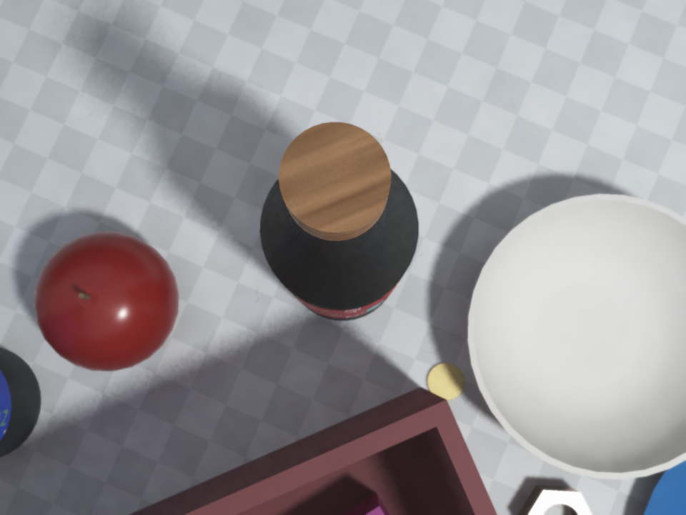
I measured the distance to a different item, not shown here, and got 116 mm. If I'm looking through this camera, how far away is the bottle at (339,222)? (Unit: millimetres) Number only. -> 222
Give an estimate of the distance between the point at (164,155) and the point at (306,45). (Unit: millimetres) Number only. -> 100
